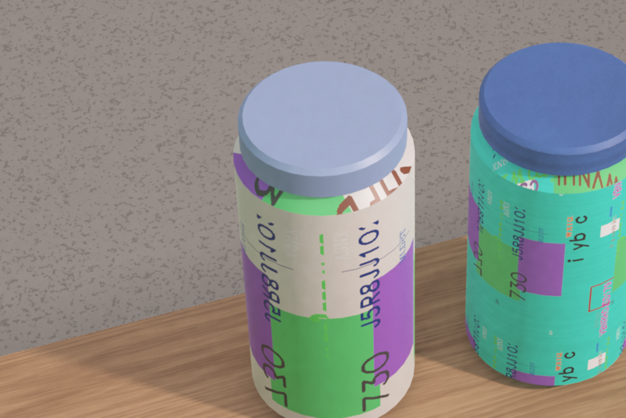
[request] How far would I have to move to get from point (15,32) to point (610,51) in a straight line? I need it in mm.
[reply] 737mm
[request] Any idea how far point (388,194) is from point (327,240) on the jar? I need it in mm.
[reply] 29mm
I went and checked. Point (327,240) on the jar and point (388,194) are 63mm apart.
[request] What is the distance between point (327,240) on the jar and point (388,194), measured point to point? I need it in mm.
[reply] 63mm
